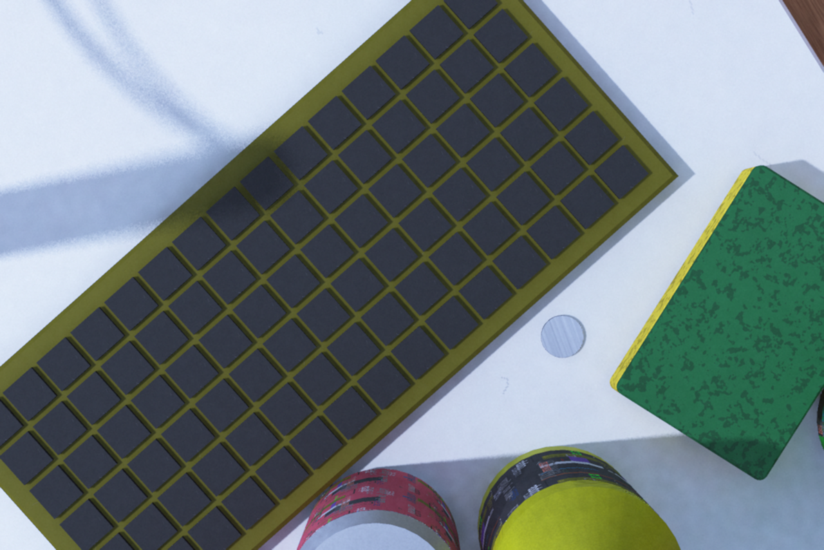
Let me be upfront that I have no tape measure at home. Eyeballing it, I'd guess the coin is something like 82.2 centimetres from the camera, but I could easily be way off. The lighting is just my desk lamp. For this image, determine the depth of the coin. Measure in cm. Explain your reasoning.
Actual size ≈ 1.8 cm
Edge pixels: (547, 321), (577, 351)
Size in the image = sqrt((577 - 547)^2 + (351 - 321)^2) = 42 px
Focal length ≈ 1650 px
Depth = focal length * actual size / size in the image = 1650 * 1.8 / 42 = 70.7 cm
